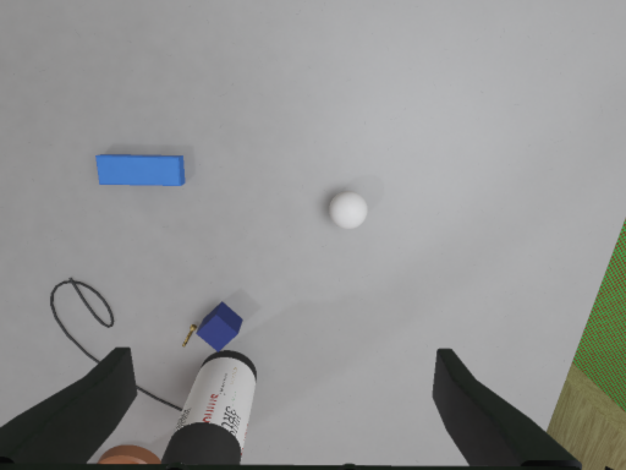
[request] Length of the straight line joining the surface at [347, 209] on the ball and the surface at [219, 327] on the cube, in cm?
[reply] 18.9 cm
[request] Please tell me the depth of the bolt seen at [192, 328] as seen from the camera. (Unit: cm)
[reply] 45.5 cm
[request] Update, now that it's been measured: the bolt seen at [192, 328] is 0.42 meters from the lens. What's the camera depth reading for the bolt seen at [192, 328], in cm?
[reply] 42 cm
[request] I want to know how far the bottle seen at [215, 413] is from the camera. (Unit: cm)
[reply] 34.5 cm
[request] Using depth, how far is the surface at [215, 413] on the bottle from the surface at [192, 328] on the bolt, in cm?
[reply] 10.3 cm
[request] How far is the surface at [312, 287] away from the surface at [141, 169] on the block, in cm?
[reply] 20.2 cm
